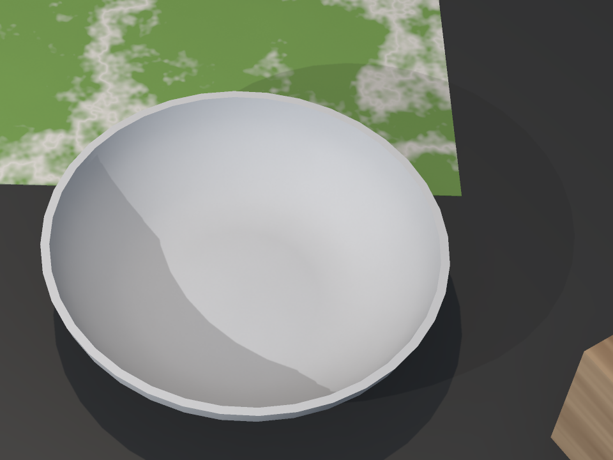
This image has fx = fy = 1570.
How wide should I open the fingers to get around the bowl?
About 5.4 in.

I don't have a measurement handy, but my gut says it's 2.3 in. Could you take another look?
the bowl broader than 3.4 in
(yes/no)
Yes.

